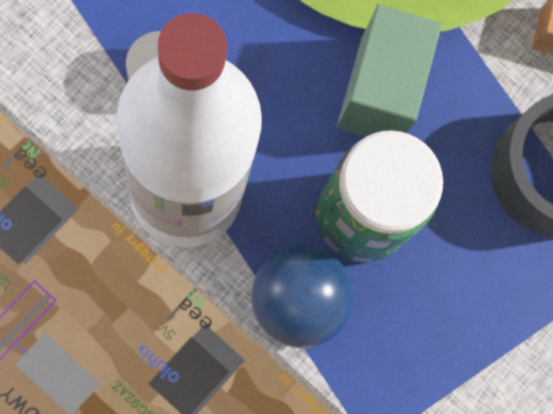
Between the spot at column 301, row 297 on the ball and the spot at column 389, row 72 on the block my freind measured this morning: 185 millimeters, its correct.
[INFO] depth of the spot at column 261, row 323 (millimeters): 868
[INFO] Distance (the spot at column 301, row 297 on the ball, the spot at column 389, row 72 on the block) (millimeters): 185
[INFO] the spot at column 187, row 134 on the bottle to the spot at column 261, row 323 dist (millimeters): 243
